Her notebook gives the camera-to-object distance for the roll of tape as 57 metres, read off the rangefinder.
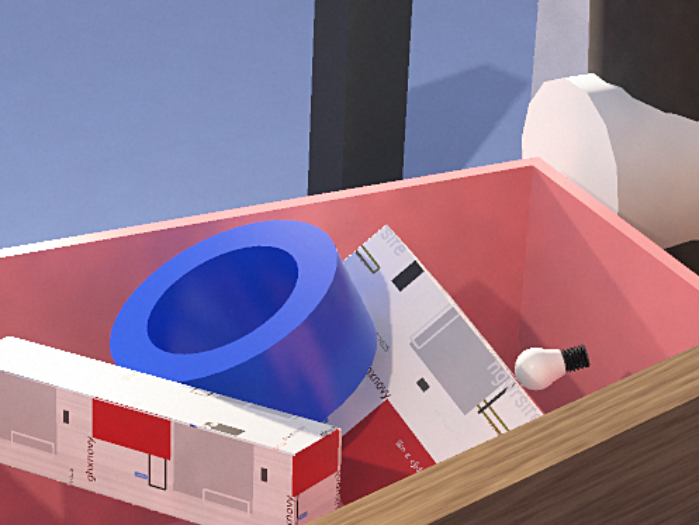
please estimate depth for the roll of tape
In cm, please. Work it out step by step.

57 metres can't be right, so I'll go by the picture.
Actual size ≈ 11.6 cm
Endpoints: (149, 277), (376, 340)
Size in pixels = √((376 − 149)² + (340 − 277)²) = 236 px
Focal length ≈ 2810 px
Distance from the camera = focal length × actual size / size in pixels = 2810 × 11.6 / 236 = 138.1 cm
